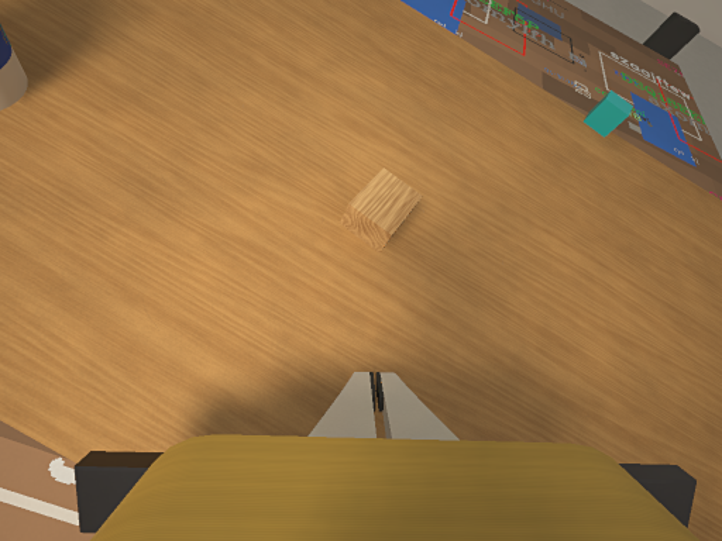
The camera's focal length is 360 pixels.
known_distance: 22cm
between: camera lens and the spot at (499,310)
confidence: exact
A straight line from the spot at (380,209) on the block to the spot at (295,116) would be 10cm long.
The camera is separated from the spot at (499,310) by 22cm.
